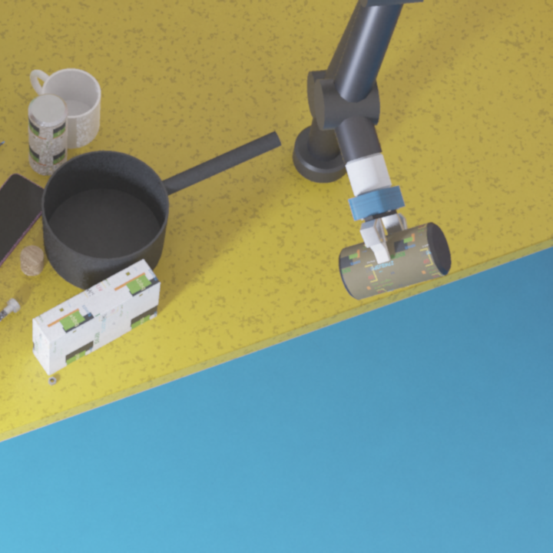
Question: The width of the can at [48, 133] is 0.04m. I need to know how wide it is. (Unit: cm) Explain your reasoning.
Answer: True size ≈ 4.0 cm (given)
So the width is 4.0 cm.
